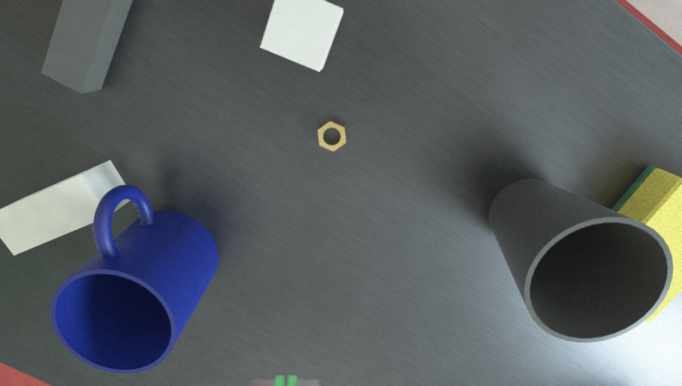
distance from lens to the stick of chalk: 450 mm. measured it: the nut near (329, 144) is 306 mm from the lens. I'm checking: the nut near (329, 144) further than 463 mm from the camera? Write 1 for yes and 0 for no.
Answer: 0
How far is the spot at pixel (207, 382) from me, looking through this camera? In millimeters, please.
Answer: The camera is 394 mm from the spot at pixel (207, 382).
